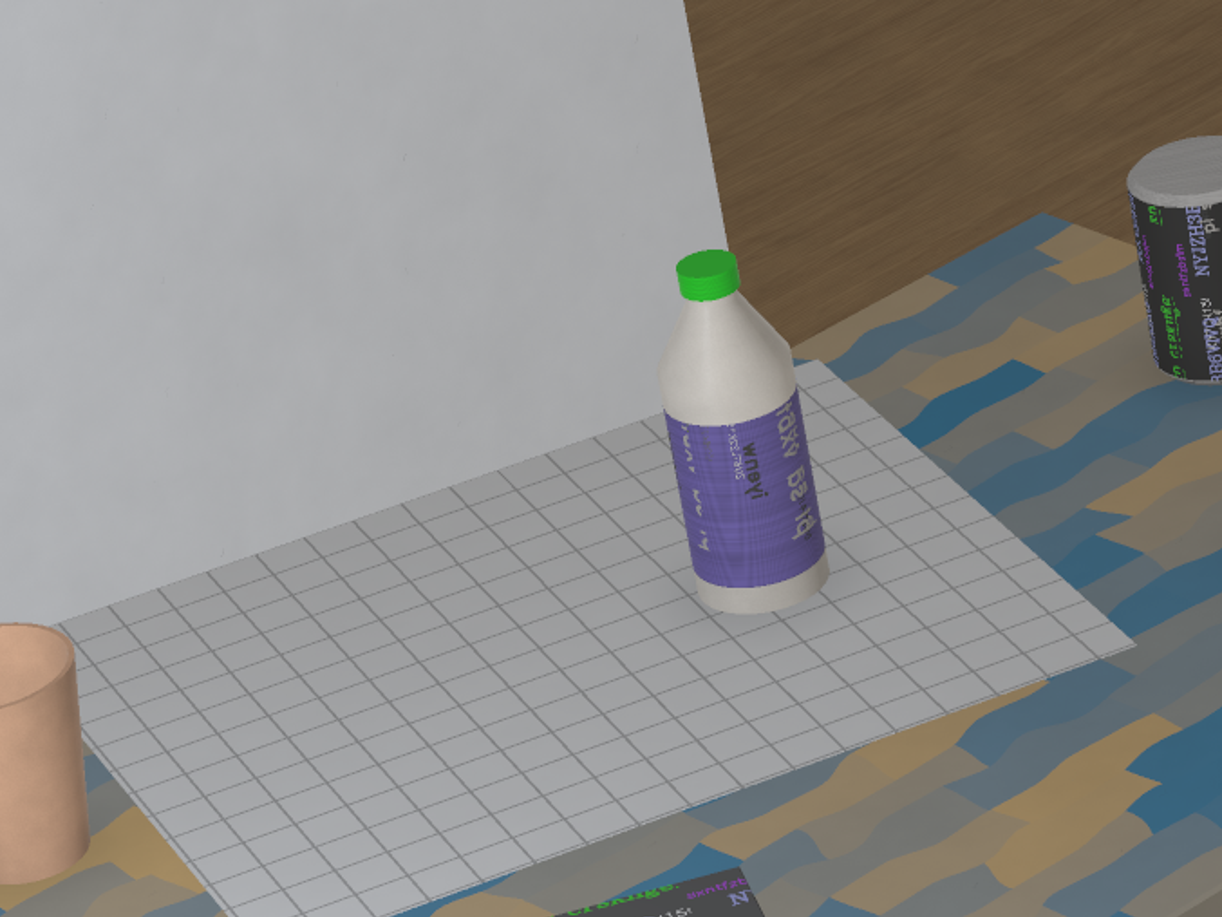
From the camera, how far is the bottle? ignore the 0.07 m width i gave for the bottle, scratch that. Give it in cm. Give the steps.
Actual span ≈ 6.5 cm
Edges: (671, 443), (801, 419)
Span in the image = √((801 − 671)² + (443 − 419)²) = 132 px
Focal length ≈ 8160 px
Distance = focal length × actual span / span in the image = 8160 × 6.5 / 132 = 401.8 cm
